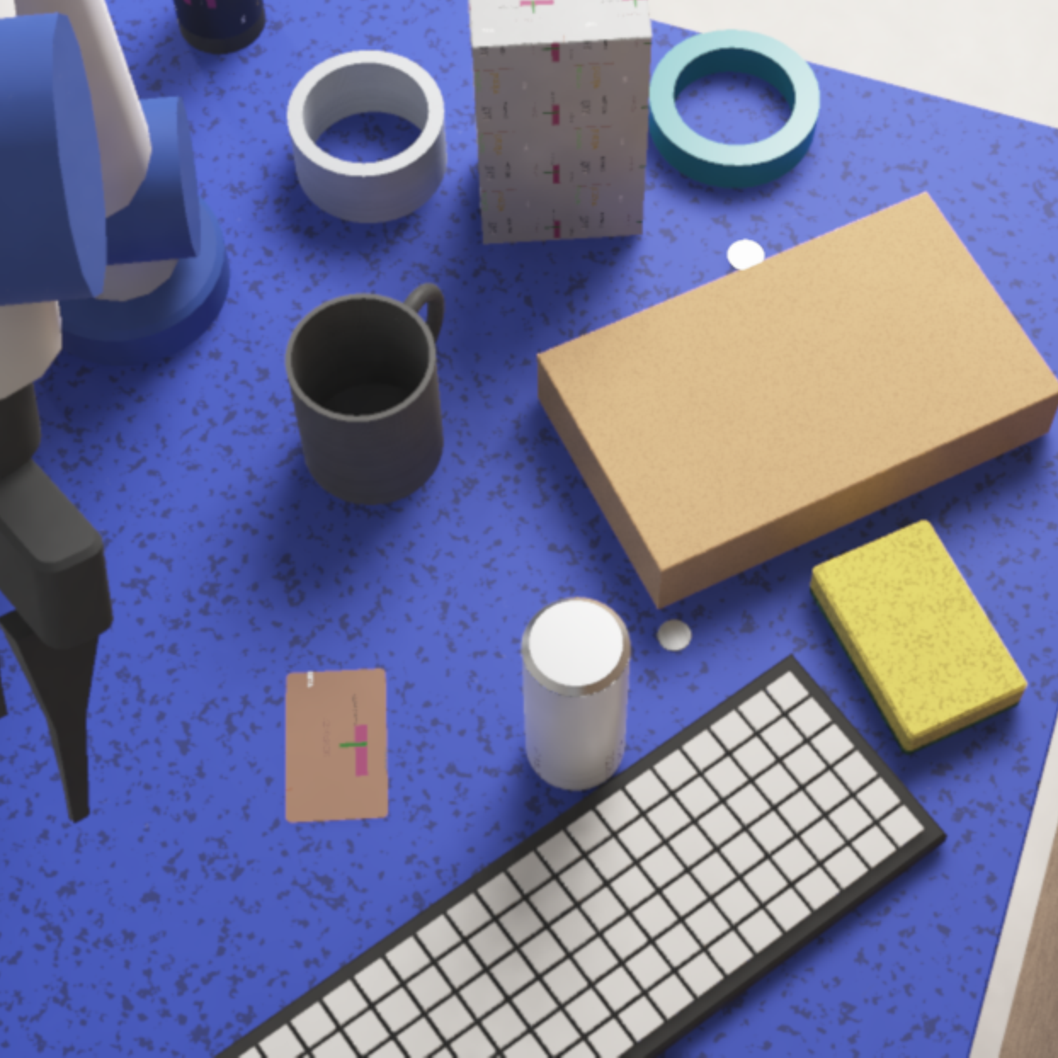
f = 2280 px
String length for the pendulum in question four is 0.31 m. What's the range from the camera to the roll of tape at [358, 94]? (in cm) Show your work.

Actual size: about 9.1 cm
Opposite edges: (291, 143), (444, 130)
Size in the image = sqrt((444 - 291)^2 + (143 - 130)^2) = 154 px
Depth = focal length * actual size / size in the image = 2280 * 9.1 / 154 = 134.7 cm
